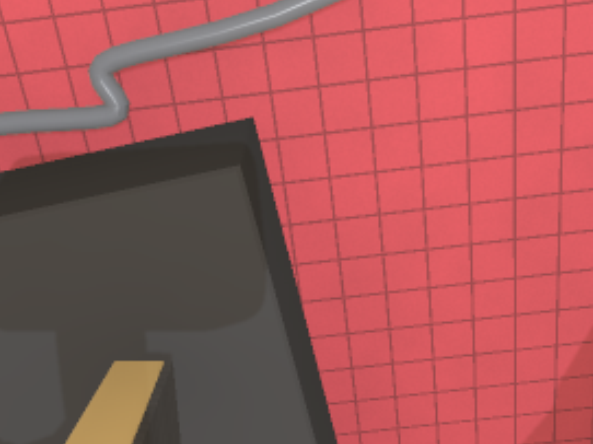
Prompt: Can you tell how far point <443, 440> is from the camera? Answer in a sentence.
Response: Point <443, 440> is at a depth of 18.2 centimetres.

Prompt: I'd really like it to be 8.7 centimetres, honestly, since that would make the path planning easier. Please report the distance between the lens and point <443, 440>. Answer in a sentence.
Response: Point <443, 440> has a depth from the camera of 18.2 centimetres.

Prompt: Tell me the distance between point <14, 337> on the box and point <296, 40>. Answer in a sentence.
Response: Going straight from point <14, 337> on the box to point <296, 40> covers 8.4 centimetres.

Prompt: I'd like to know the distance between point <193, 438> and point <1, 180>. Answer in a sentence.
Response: As the crow flies, point <193, 438> to point <1, 180> is 7 centimetres.

